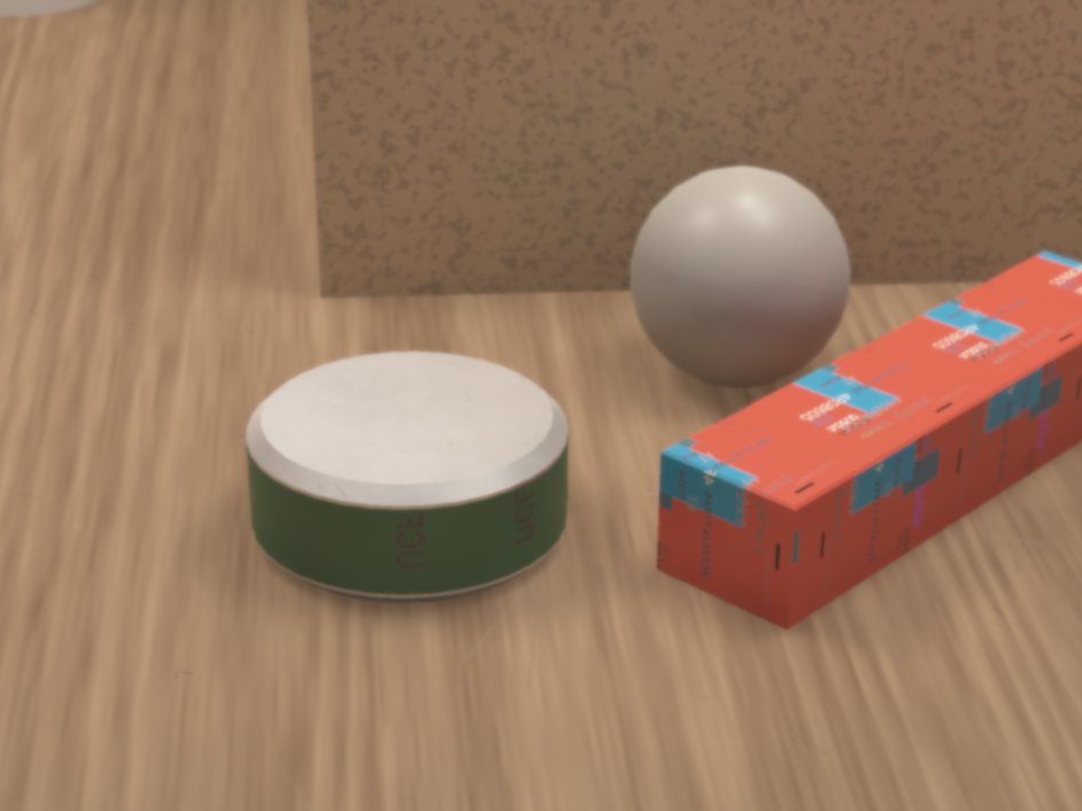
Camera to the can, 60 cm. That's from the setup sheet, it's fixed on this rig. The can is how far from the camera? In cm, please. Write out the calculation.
Depth ≈ 60.0 cm, as given
No estimate is needed, so the answer is 60.0 cm.
